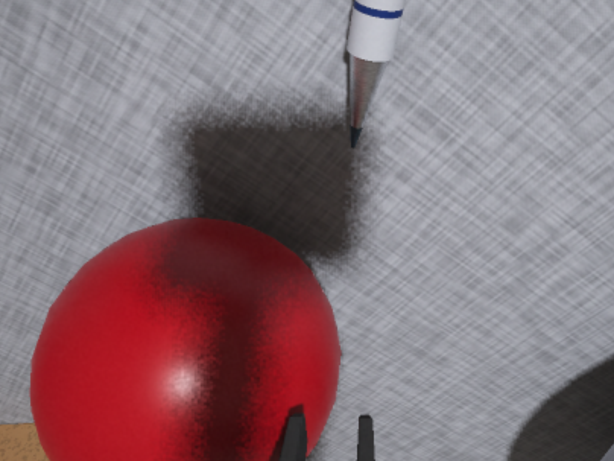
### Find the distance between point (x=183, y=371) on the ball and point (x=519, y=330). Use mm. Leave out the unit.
115

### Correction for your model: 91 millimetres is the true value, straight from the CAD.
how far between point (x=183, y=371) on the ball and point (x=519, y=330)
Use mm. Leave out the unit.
91

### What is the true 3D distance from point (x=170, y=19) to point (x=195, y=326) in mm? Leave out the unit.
57

